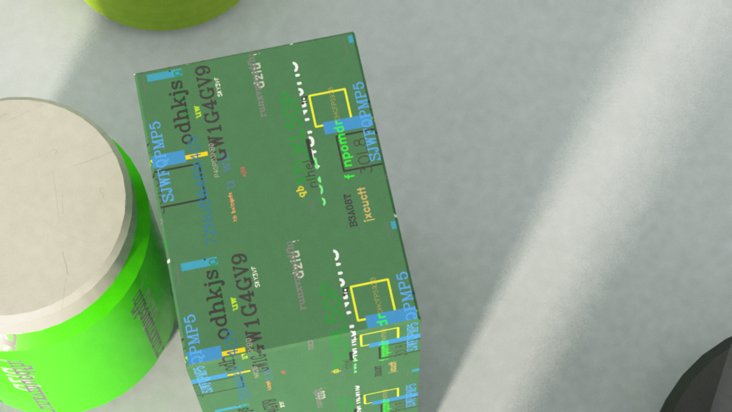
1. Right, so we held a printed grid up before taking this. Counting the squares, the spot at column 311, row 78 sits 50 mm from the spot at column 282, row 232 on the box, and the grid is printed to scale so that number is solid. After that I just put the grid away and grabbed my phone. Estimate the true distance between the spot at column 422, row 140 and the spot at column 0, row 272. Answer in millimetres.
194 mm.
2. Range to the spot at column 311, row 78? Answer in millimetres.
528 mm.
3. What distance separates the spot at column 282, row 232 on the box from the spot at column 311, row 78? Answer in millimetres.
50 mm.
